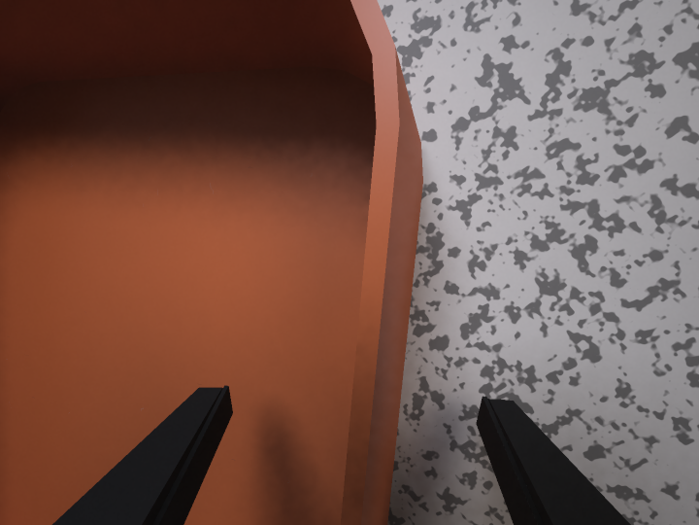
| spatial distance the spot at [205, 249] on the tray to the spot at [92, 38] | 57 mm |
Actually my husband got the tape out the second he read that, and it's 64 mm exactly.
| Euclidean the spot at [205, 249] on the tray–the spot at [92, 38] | 64 mm |
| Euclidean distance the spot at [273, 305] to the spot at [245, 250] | 20 mm |
